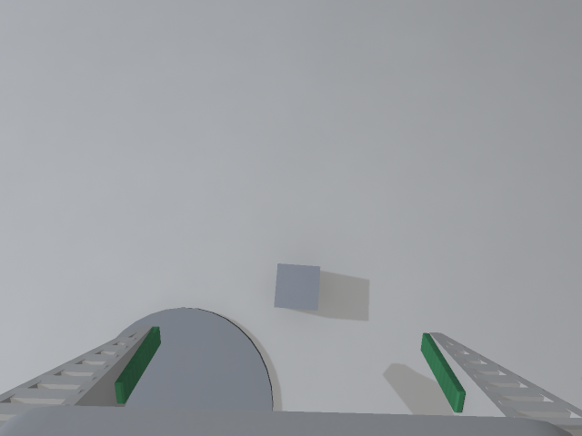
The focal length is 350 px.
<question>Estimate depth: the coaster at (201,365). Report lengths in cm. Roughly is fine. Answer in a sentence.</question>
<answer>The distance between the lens and the coaster at (201,365) is 19 cm.</answer>
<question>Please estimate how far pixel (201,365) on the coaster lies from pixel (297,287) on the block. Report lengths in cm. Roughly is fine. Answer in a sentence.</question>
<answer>In the real scene, pixel (201,365) on the coaster and pixel (297,287) on the block are separated by 7 cm, point to point.</answer>
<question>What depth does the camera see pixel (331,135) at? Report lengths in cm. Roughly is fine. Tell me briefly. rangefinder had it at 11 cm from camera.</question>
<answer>Along the camera's viewing axis, pixel (331,135) is 11 cm out.</answer>
